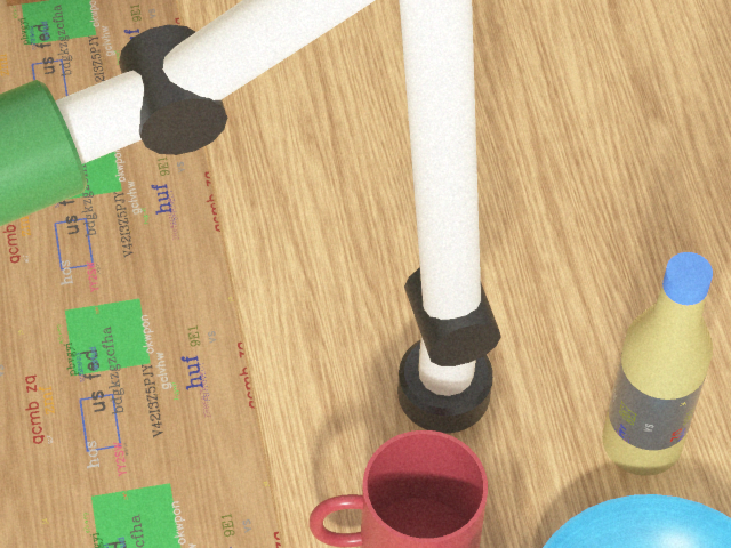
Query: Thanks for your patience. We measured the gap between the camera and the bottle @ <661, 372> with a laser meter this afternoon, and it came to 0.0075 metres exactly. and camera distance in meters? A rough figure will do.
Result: About 1.4 metres, going by the photo. Is 0.0075 metres a typo?
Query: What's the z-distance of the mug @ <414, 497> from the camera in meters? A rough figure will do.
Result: Roughly 1.5 metres.
